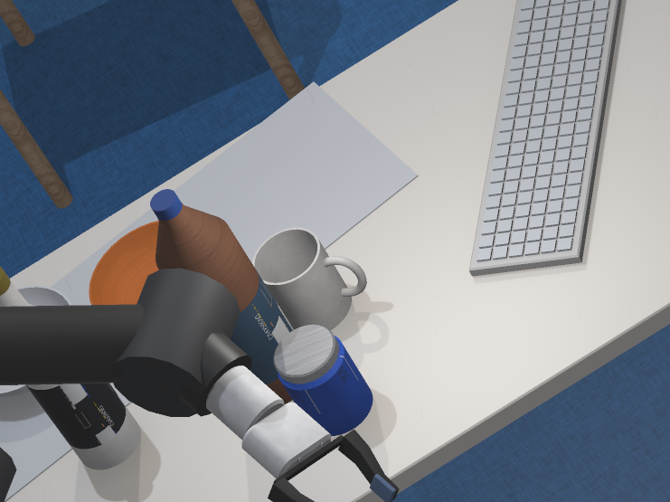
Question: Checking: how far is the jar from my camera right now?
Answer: 374 centimetres

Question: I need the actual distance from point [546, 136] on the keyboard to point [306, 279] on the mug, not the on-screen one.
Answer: 33 centimetres

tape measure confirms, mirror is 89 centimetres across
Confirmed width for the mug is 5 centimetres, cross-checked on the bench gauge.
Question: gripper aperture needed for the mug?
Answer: 5 centimetres

